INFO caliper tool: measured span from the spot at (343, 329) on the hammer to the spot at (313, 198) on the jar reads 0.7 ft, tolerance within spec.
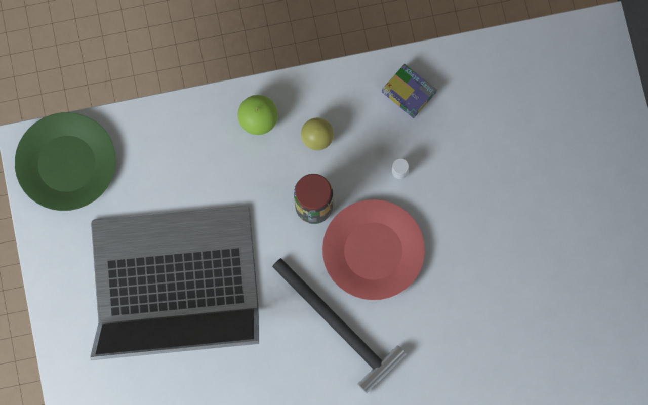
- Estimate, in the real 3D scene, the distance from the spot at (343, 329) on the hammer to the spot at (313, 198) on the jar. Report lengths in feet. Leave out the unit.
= 0.7
